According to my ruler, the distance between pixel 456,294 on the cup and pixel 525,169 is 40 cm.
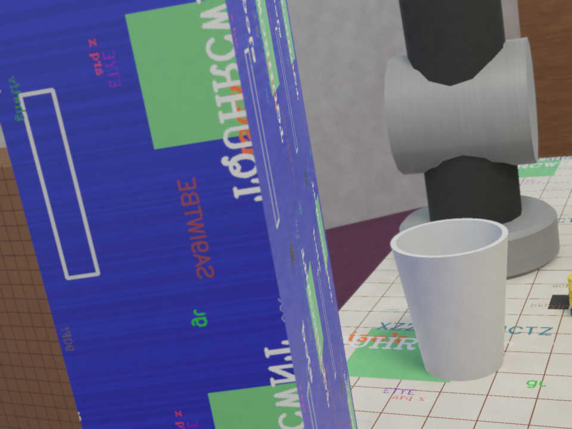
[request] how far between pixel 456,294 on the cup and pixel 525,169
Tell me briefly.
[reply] Straight-line distance, pixel 456,294 on the cup to pixel 525,169: 40 cm.
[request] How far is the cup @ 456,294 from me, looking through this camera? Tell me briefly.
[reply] Measured from the camera, the cup @ 456,294 is 36.8 cm away.
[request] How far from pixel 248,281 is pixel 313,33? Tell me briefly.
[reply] Pixel 313,33 and pixel 248,281 are 244 cm apart.
